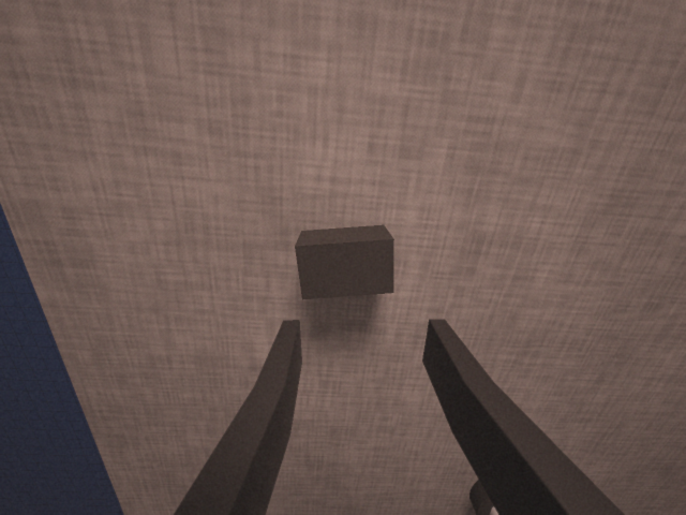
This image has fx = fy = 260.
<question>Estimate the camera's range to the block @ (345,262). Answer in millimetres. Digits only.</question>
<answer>150</answer>
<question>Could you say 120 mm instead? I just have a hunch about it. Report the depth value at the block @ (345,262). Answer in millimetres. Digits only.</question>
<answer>150</answer>
